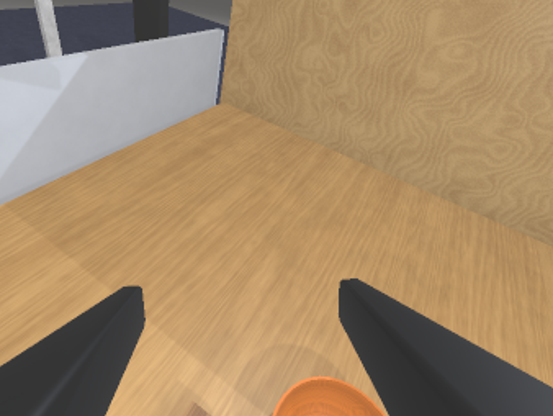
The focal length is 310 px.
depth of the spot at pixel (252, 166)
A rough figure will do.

73 centimeters

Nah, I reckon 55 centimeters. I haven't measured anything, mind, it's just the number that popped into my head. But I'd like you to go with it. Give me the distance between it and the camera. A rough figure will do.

73 centimeters

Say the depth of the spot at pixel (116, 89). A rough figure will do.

61 centimeters

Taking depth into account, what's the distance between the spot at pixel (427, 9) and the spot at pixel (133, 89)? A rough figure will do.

63 centimeters

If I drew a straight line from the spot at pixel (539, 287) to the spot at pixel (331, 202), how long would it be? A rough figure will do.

41 centimeters

